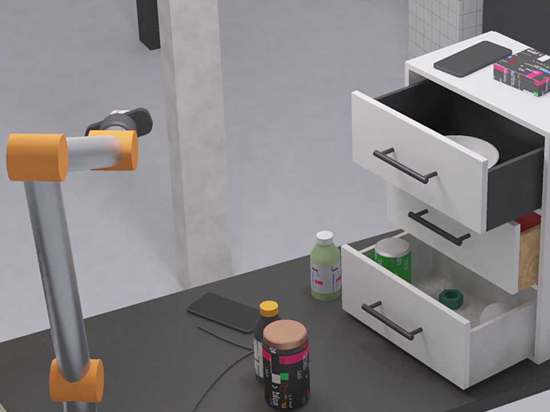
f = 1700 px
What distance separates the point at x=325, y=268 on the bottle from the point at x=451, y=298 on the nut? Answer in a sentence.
Going straight from the point at x=325, y=268 on the bottle to the point at x=451, y=298 on the nut covers 0.24 m.

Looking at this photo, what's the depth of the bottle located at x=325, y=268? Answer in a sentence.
The camera is separated from the bottle located at x=325, y=268 by 3.11 m.

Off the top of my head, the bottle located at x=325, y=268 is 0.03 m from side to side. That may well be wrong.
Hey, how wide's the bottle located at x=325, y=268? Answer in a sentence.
The true width of the bottle located at x=325, y=268 is 0.05 m.

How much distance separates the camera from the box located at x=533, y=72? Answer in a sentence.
The z-distance from the camera to the box located at x=533, y=72 is 2.86 m.

